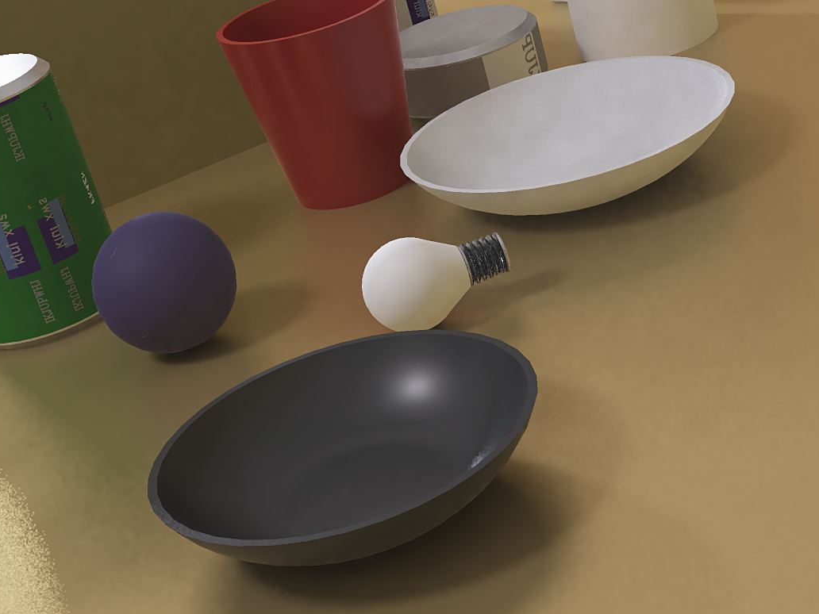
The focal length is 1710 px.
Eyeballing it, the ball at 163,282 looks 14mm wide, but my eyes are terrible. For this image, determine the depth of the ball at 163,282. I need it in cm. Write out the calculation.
Actual span ≈ 5.5 cm
Opposite edges: (99, 252), (229, 312)
Span in pixels = √((229 - 99)² + (312 - 252)²) = 143 px
Distance = focal length × actual span / span in pixels = 1710 × 5.5 / 143 = 65.8 cm
